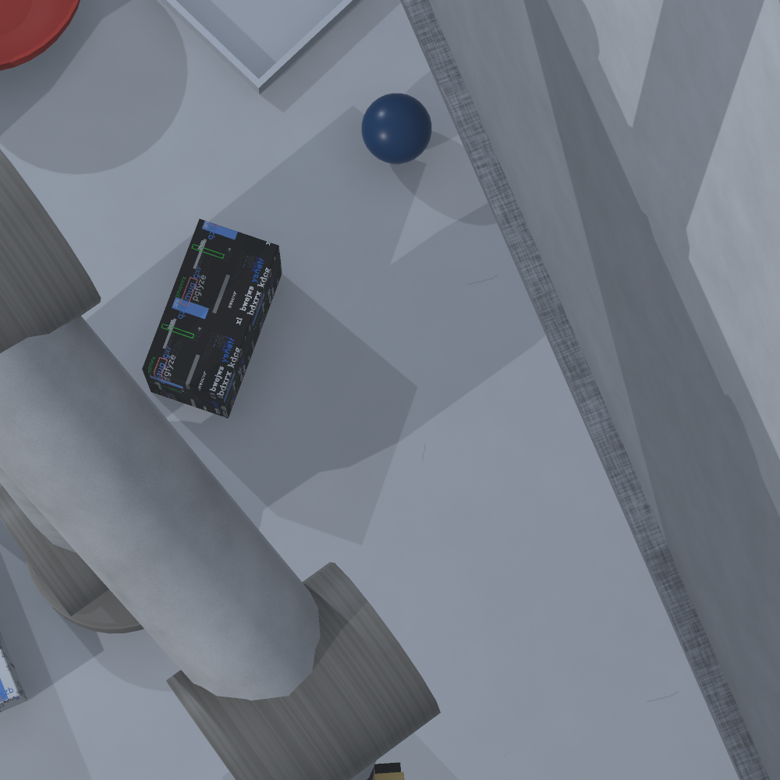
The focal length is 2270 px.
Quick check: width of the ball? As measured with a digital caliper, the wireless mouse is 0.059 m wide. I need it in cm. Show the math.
Depth ~ 181.1 cm
Edges: (362, 128), (431, 128)
Apparent size = 431 - 362 = 69 px
Real size = depth * apparent size / focal length = 181.1 * 69 / 2270 = 5.5 cm
